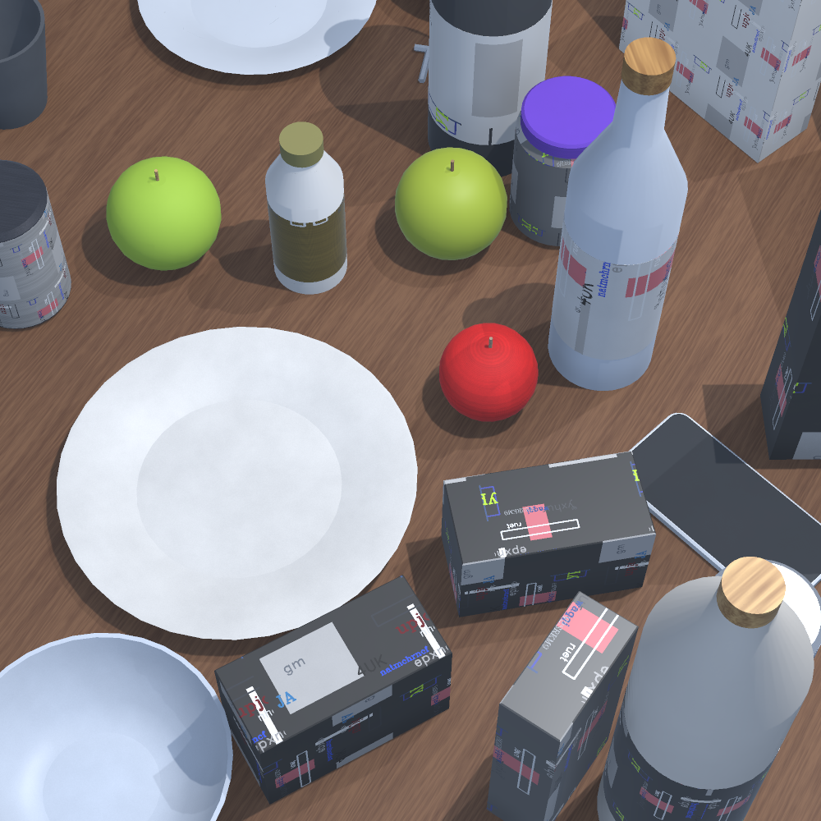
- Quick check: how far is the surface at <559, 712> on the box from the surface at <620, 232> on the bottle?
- 32 centimeters
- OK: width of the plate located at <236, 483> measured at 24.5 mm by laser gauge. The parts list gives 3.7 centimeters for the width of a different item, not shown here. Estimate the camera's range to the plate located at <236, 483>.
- 118.9 centimeters
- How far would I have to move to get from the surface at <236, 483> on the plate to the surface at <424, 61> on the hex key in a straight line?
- 41.5 centimeters
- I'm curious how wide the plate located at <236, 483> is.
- That 24.5 mm doesn't fit this picture. I'd estimate 24.5 centimeters.
